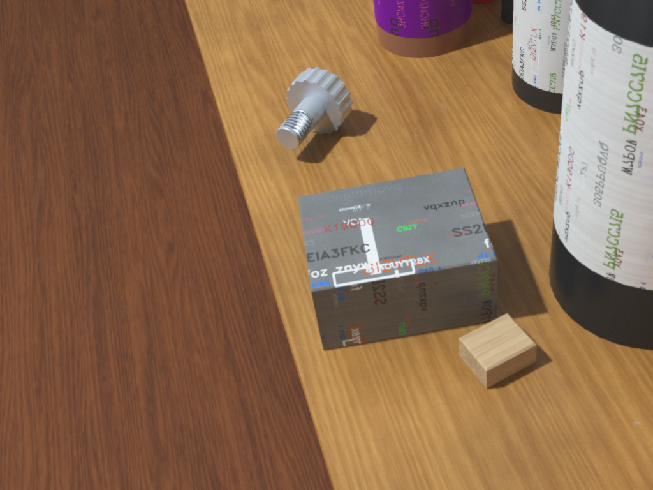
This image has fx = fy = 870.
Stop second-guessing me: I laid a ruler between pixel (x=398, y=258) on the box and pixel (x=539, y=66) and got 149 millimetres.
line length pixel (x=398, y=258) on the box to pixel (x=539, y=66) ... 149 millimetres
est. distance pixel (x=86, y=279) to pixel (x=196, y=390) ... 302 millimetres
